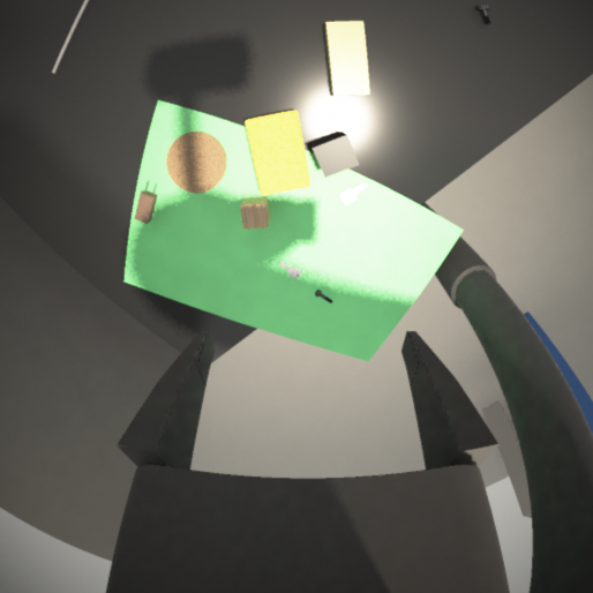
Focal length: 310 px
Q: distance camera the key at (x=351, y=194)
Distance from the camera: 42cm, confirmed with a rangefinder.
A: 42cm, going by the figure you gave.
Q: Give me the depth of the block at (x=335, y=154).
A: It's 34.2cm away.
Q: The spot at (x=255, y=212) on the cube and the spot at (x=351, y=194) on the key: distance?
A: Straight line: 13.7cm.
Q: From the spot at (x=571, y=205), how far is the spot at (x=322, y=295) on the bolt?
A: 145.5cm
